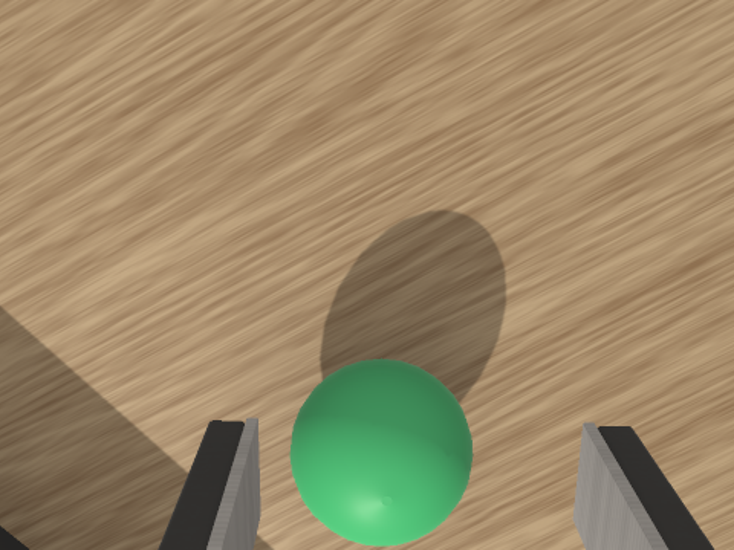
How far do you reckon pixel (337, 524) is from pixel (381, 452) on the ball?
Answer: ~28 mm
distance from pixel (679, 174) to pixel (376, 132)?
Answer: roughly 99 mm
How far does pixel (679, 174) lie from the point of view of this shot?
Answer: That's 253 mm.
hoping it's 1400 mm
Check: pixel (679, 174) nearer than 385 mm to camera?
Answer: yes
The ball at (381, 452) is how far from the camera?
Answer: 217 mm, roughly.
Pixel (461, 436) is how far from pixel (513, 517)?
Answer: roughly 74 mm
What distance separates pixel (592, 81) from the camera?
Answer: The camera is 244 mm from pixel (592, 81).
